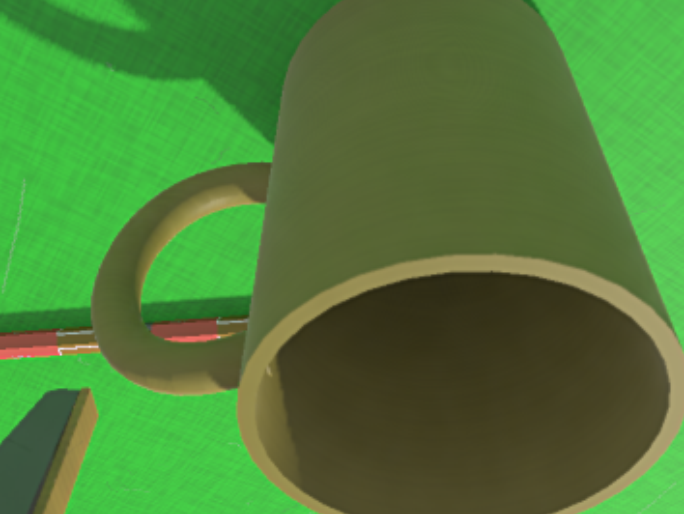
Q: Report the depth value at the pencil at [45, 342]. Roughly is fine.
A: About 26 cm
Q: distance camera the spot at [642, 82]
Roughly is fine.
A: About 20 cm
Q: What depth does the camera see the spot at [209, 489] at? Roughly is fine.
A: About 32 cm
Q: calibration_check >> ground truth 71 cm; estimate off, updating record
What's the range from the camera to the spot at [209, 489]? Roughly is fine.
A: 71 cm
